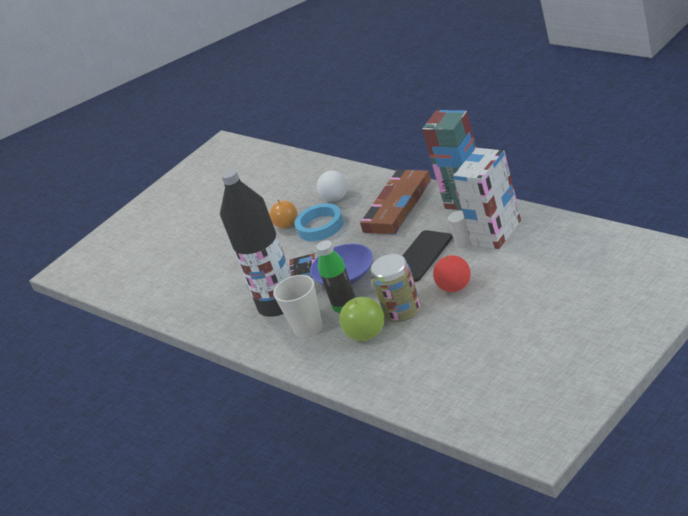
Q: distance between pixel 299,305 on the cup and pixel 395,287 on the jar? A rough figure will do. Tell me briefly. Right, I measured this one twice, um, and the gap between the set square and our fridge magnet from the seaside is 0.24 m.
About 0.2 m.

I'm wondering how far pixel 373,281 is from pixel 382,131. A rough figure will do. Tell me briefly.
It's about 2 m.

